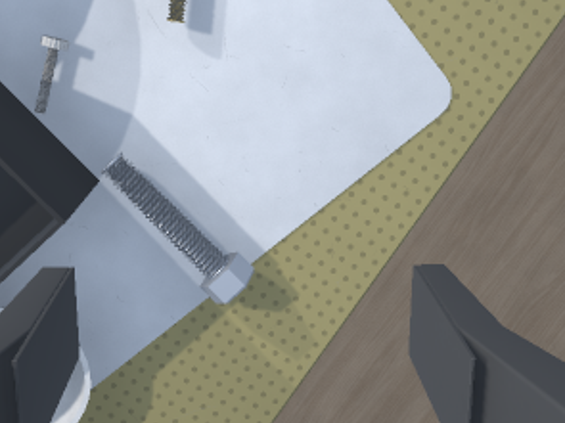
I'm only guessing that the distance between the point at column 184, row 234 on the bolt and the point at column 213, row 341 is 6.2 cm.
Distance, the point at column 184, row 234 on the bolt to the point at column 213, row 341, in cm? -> 7.3 cm
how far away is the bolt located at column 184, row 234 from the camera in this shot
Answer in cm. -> 36.8 cm
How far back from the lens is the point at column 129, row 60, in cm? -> 35.9 cm
